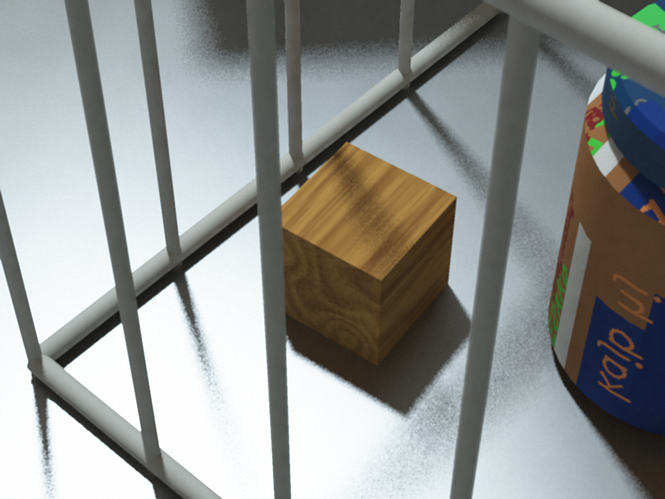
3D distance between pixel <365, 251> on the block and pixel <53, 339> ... 3.6in
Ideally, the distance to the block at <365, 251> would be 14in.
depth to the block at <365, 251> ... 14.5in
